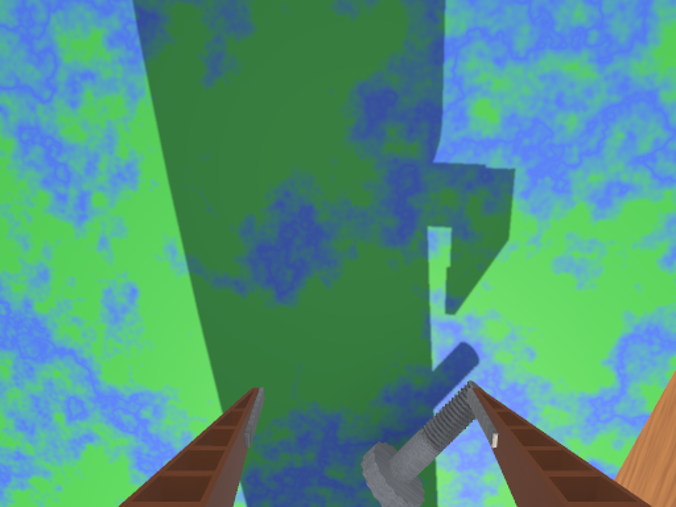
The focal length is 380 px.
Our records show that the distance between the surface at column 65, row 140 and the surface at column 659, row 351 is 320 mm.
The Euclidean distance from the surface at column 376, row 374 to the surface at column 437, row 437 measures 42 mm.
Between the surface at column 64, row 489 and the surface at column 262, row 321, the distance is 170 mm.
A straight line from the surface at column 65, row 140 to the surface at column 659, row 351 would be 320 mm long.
